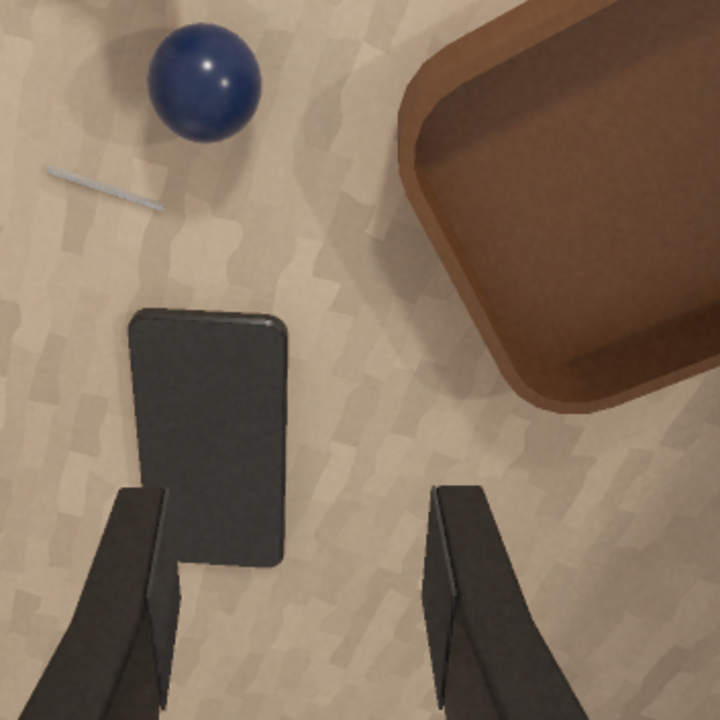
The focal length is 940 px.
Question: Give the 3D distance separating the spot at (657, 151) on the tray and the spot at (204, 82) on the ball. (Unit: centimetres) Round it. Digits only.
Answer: 17

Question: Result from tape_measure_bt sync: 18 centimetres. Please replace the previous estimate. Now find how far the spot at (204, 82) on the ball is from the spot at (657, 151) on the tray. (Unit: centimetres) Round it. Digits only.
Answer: 18

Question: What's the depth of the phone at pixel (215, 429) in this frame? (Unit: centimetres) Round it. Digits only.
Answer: 45

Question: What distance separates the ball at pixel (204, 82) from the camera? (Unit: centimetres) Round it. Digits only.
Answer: 33

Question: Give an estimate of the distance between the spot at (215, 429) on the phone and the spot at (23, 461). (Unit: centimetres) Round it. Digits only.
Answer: 11

